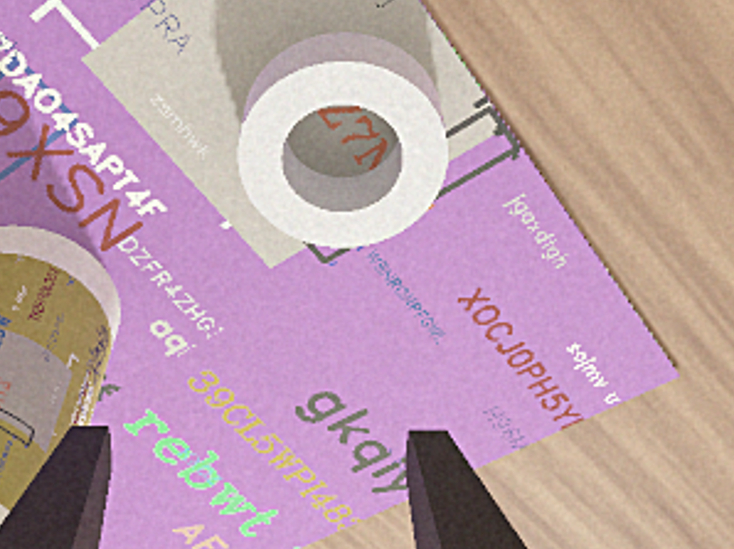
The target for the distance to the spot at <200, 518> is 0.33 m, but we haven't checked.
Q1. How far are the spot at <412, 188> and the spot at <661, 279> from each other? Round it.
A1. about 0.09 m

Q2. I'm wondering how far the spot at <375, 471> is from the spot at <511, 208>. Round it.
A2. about 0.11 m

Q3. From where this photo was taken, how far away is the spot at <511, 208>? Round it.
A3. about 0.3 m

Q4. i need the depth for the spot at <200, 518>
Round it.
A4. about 0.37 m

